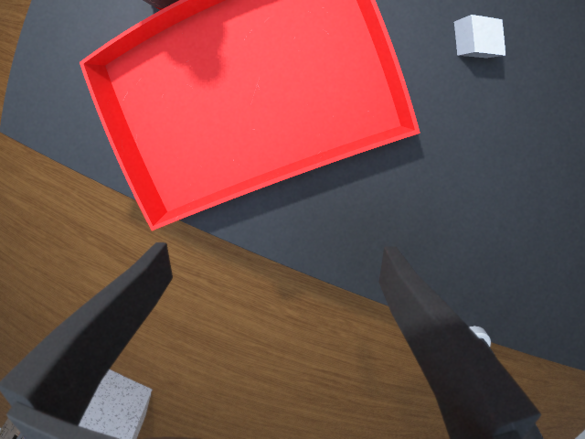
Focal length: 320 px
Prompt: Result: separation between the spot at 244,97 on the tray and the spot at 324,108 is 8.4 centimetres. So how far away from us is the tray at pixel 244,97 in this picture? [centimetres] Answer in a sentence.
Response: The distance between the lens and the tray at pixel 244,97 is 31.2 centimetres.

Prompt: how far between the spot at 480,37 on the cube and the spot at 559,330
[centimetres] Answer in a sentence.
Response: The spot at 480,37 on the cube and the spot at 559,330 are 55.3 centimetres apart.

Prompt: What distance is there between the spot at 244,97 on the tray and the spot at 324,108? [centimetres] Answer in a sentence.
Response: As the crow flies, the spot at 244,97 on the tray to the spot at 324,108 is 8.4 centimetres.

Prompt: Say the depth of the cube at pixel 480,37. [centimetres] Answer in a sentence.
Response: The range from the camera to the cube at pixel 480,37 is 24.7 centimetres.

